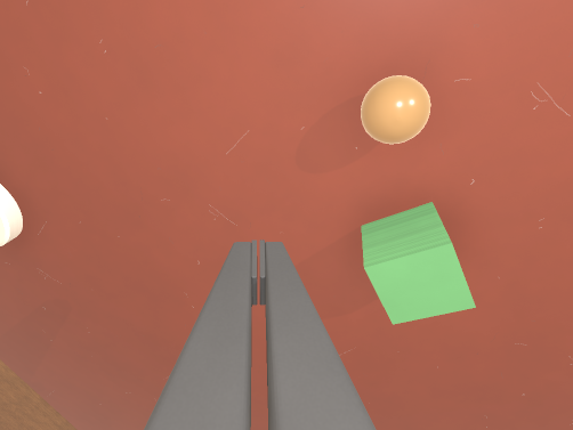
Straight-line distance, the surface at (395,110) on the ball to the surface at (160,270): 28.5 centimetres.
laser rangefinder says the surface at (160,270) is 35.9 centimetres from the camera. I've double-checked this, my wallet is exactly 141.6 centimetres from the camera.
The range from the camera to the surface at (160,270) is 35.9 centimetres.
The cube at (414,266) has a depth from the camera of 23.5 centimetres.
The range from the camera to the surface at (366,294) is 33 centimetres.
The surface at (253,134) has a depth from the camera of 26.7 centimetres.
